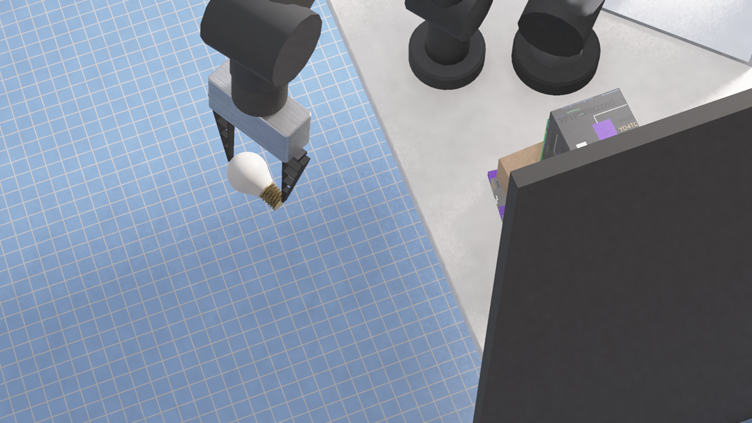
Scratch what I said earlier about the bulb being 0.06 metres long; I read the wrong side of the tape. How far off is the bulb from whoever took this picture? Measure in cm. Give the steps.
Physical size ~ 8.3 cm
Endpoints: (232, 158), (280, 206)
Size in pixels = sqrt((280 - 232)**2 + (206 - 158)**2) = 68 px
Focal length ~ 1480 px
Distance = focal length * physical size / size in pixels = 1480 * 8.3 / 68 = 180.6 cm
